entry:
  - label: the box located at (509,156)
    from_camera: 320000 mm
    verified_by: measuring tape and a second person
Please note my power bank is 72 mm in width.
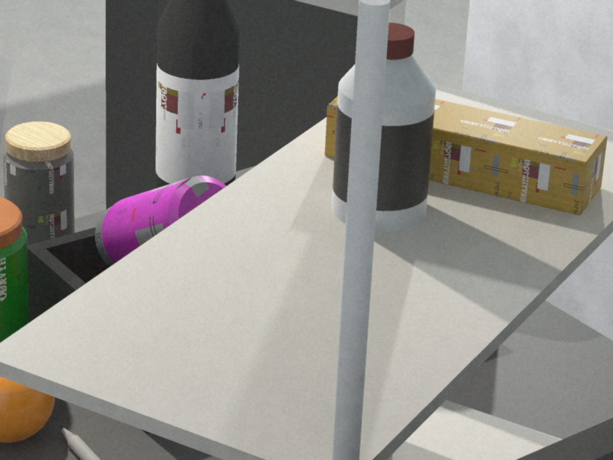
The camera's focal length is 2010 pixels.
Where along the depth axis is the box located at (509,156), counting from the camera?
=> 320000 mm can't be right. It looks like about 1338 mm.
